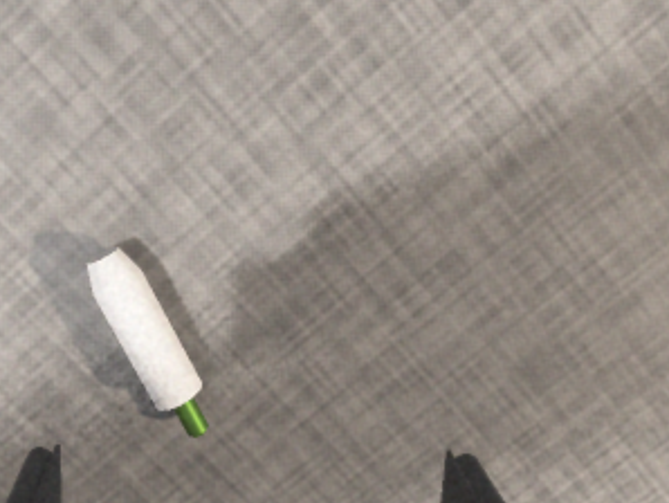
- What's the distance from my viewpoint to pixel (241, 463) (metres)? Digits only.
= 0.203
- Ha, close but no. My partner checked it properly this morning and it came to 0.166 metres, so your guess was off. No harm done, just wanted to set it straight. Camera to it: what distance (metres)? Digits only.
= 0.166
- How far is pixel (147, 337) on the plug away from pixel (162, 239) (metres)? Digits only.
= 0.019
